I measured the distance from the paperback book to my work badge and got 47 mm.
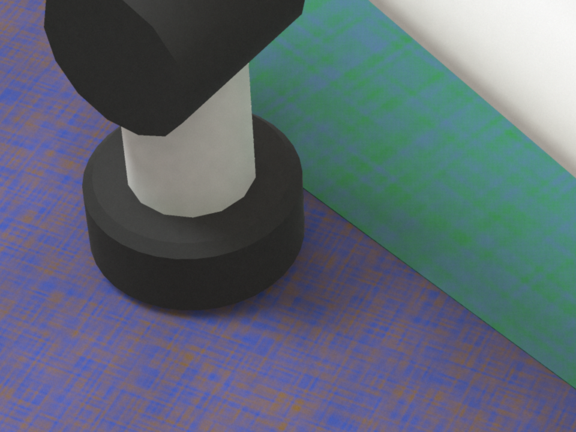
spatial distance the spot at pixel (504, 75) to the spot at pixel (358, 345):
259 mm
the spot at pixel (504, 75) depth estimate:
555 mm
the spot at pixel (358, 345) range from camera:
799 mm
